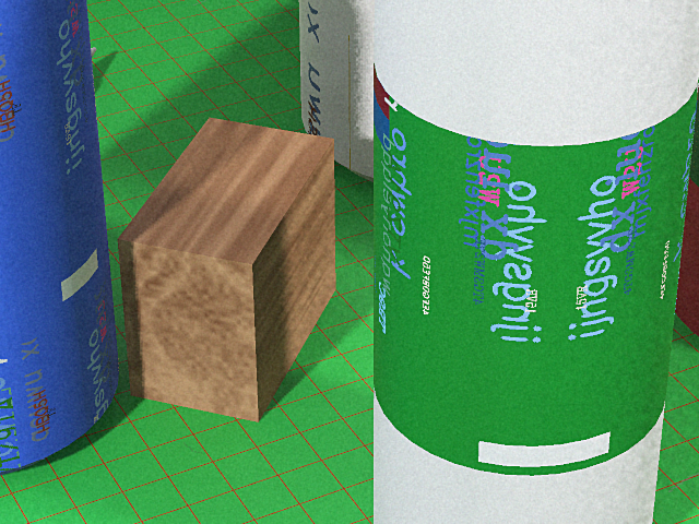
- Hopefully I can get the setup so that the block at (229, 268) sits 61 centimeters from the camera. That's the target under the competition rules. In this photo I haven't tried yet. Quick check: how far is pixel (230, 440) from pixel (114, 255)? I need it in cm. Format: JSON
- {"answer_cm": 8.2}
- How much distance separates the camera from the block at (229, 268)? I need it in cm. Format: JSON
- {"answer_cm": 45.1}
